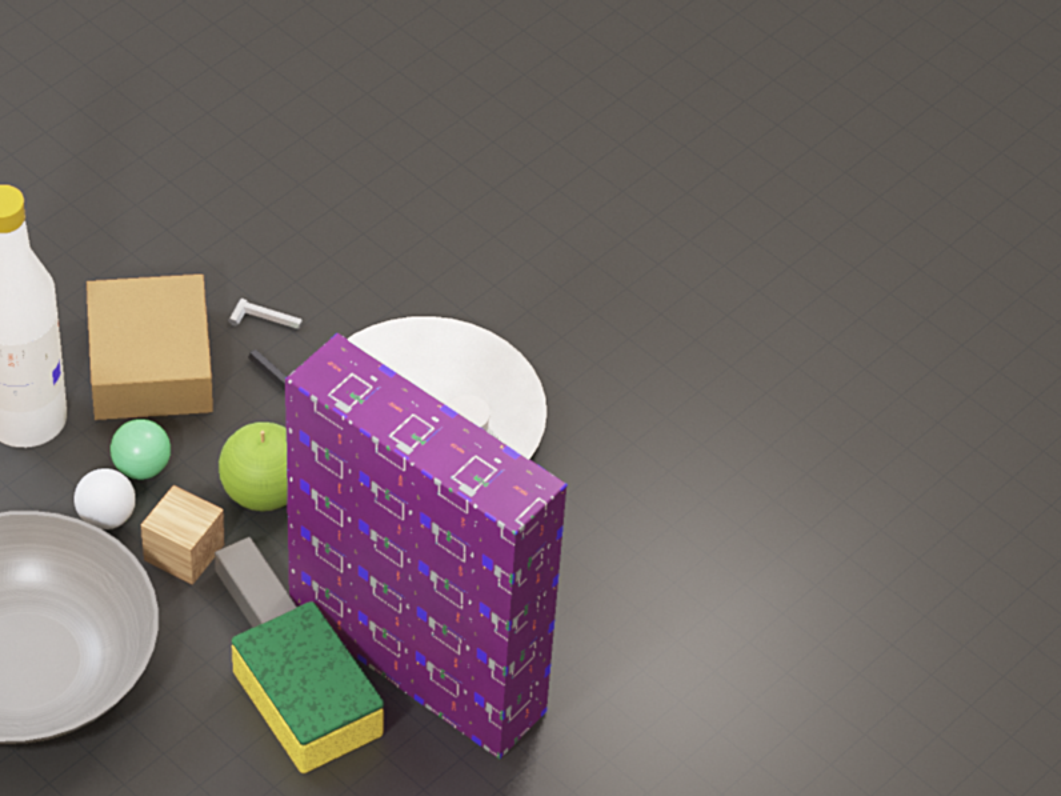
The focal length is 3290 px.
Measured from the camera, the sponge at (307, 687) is 2.2 m away.
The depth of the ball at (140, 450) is 2.4 m.
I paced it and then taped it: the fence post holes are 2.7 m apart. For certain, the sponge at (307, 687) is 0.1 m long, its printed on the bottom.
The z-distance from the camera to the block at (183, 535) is 2.2 m.
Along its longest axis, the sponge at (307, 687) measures 0.1 m.
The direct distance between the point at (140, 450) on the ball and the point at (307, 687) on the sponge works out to 0.2 m.
